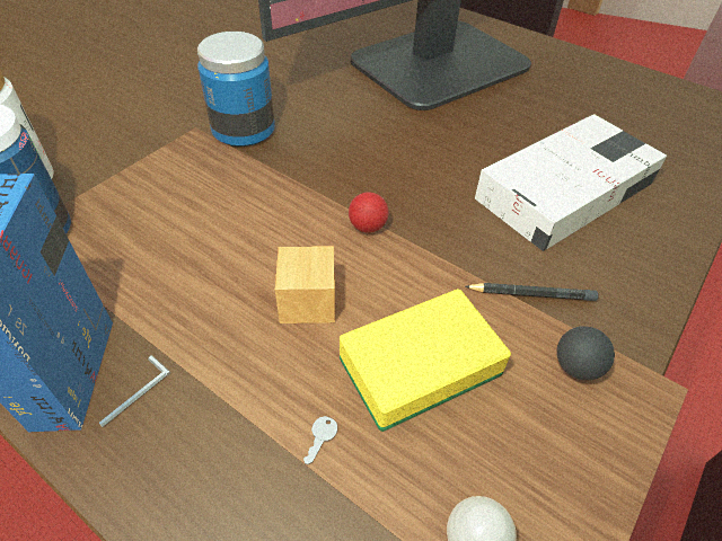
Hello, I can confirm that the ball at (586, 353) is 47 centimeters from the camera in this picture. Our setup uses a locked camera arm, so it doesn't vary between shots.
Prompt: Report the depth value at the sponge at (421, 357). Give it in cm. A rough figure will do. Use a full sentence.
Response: Along the camera's viewing axis, the sponge at (421, 357) is 47 centimeters out.

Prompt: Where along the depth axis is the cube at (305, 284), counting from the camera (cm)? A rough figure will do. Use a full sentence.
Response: The scene depth at the cube at (305, 284) is 50 centimeters.

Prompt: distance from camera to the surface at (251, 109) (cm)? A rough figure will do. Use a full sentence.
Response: The surface at (251, 109) has a depth from the camera of 68 centimeters.

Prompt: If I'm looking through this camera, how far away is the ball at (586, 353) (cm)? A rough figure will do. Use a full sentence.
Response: The z-distance from the camera to the ball at (586, 353) is 47 centimeters.

